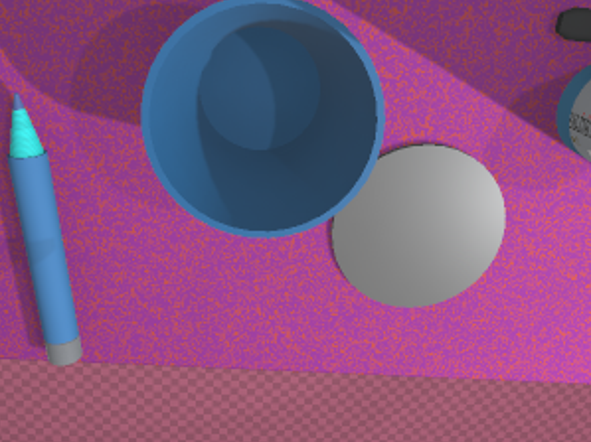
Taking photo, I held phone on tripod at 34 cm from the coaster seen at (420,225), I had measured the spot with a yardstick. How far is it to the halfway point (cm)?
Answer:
17 cm
